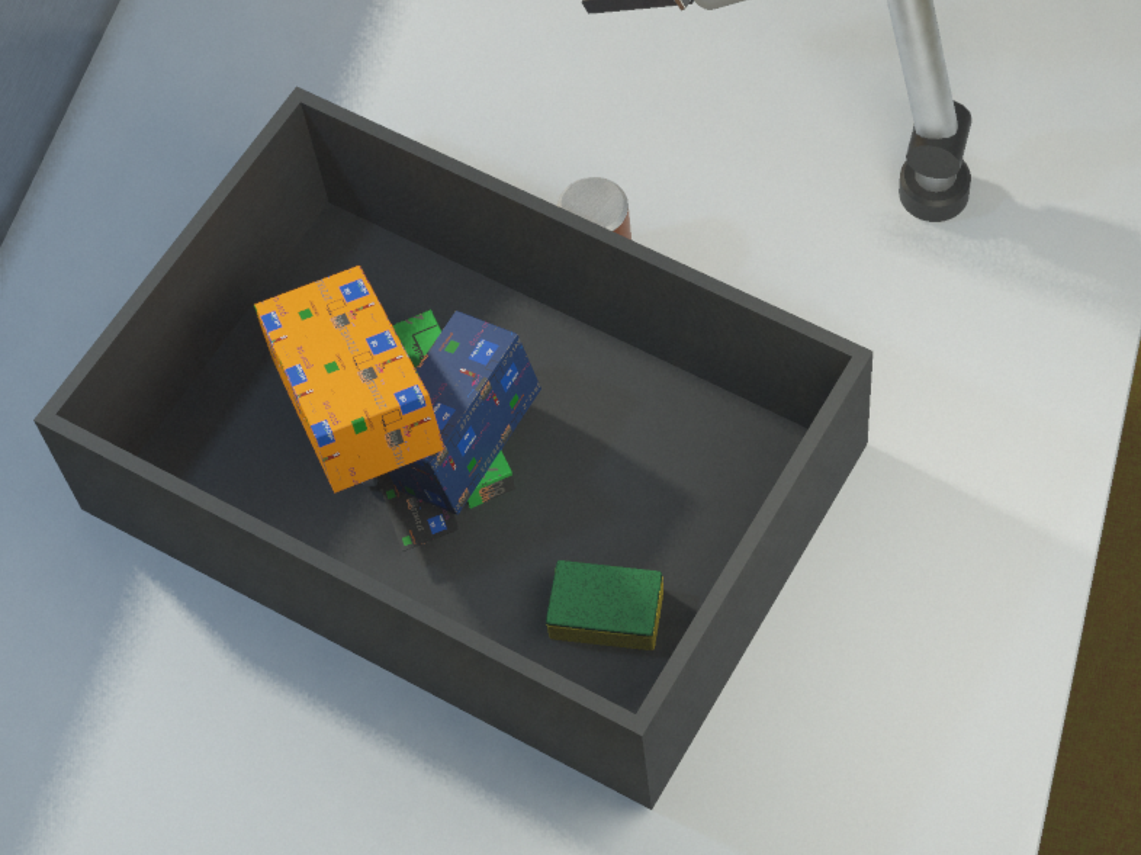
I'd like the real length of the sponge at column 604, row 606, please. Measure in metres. 0.1
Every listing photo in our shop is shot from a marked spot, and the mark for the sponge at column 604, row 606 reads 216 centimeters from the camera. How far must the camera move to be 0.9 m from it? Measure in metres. 1.26
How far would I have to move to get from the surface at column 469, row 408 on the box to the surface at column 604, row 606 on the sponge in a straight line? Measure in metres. 0.21
